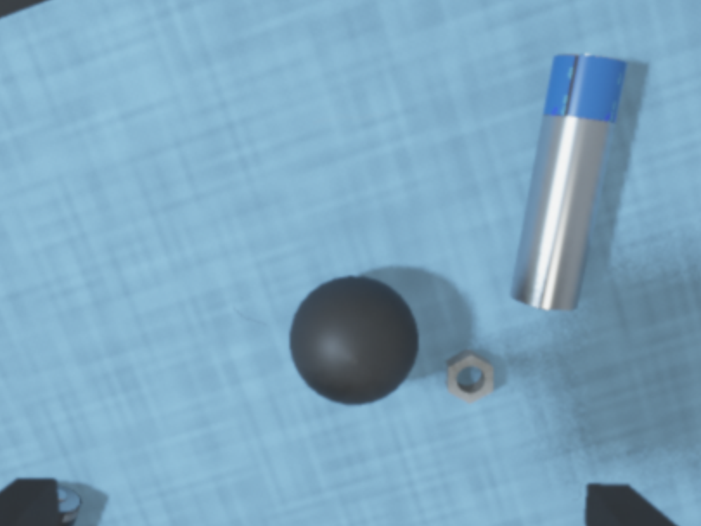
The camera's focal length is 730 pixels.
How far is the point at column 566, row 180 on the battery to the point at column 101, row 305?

about 13.5 cm

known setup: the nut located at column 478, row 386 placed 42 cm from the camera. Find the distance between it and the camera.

42 cm

